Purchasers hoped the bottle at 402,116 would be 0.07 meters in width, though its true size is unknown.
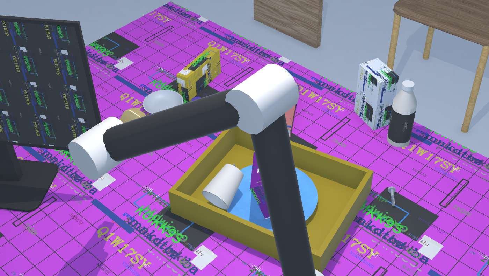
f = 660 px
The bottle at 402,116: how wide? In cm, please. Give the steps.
Depth ≈ 170.4 cm
Opposite edges: (391, 111), (414, 115)
Apparent span = √((414 - 391)² + (115 - 111)²) = 23 px
Real span = depth × apparent span / focal length = 170.4 × 23 / 660 = 5.9 cm
